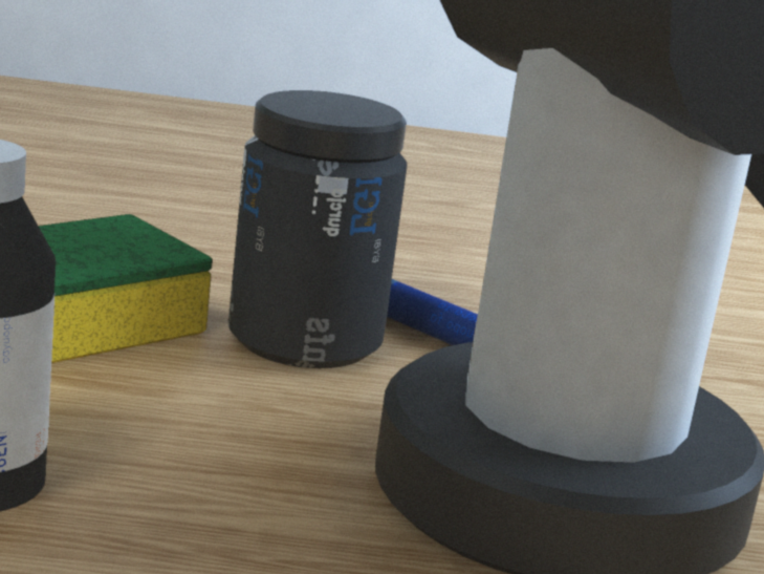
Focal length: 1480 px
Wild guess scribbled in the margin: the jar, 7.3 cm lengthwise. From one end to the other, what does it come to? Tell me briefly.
Along its longest axis, the jar measures 11.8 cm.

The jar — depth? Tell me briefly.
The range from the camera to the jar is 60.1 cm.

